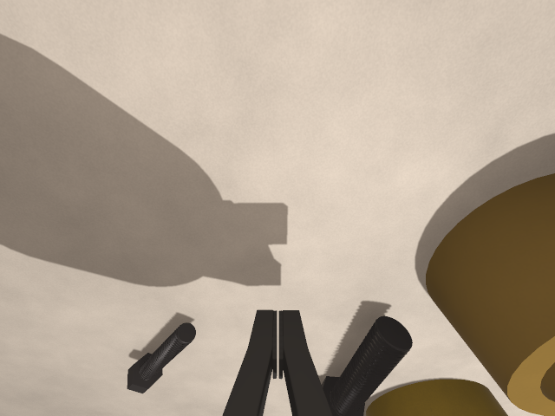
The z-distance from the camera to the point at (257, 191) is 9 centimeters.
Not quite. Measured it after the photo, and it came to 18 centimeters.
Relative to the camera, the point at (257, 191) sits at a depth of 18 centimeters.
